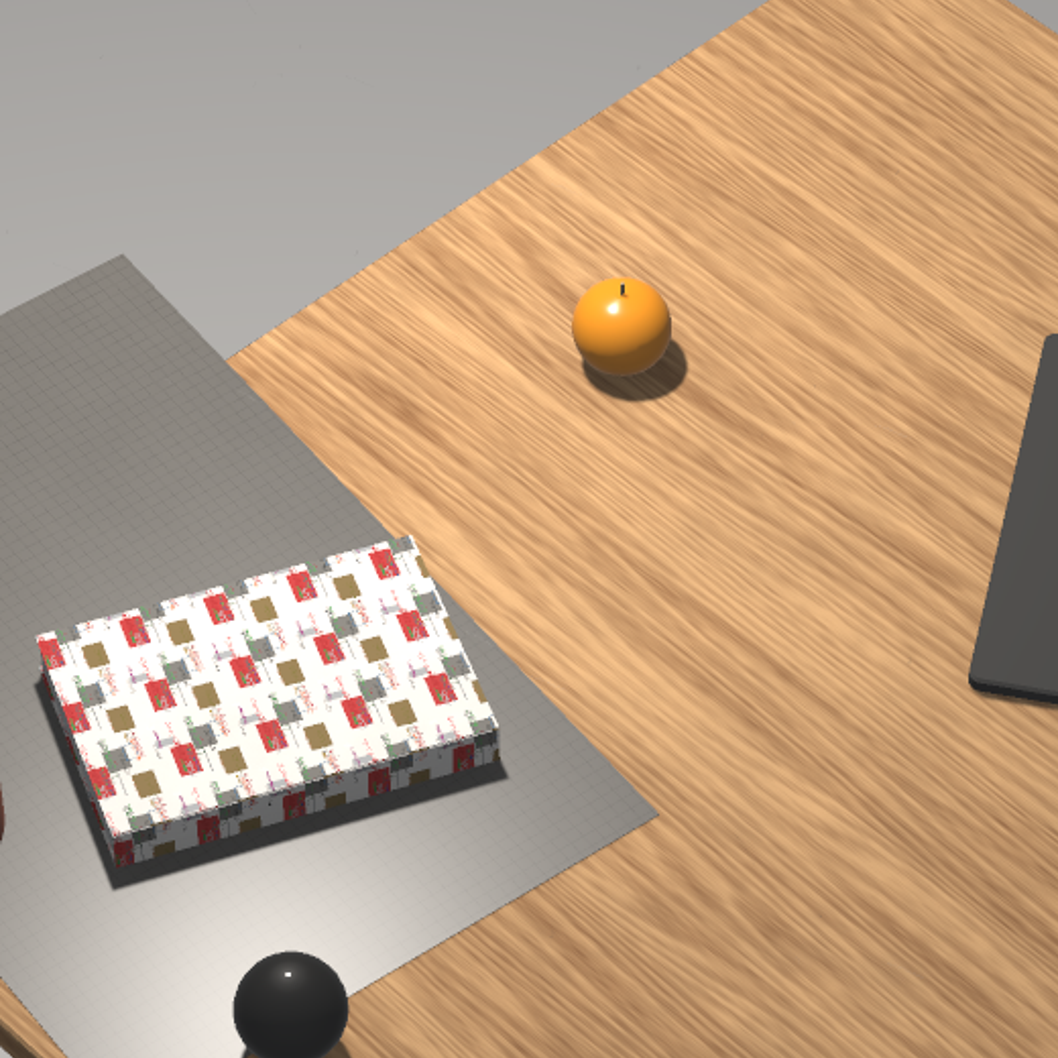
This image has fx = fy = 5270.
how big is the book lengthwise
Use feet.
0.8ft
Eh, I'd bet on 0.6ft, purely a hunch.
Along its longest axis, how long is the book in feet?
0.8ft
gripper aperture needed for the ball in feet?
0.2ft
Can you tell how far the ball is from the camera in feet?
9.9ft
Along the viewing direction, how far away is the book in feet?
10.5ft
